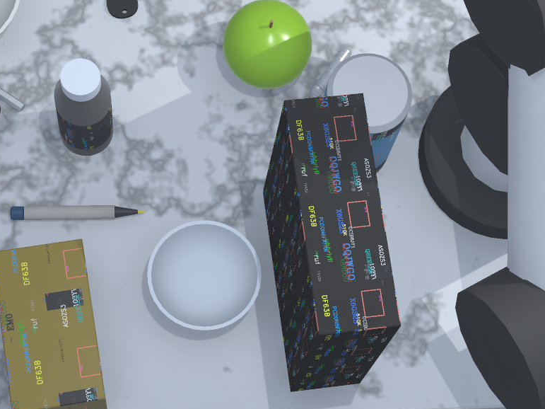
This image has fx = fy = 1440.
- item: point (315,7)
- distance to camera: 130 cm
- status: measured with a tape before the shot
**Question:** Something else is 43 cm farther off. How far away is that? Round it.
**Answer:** 173 cm

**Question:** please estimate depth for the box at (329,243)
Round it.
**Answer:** 101 cm

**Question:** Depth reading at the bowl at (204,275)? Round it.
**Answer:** 121 cm

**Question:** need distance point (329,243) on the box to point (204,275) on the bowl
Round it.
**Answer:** 22 cm

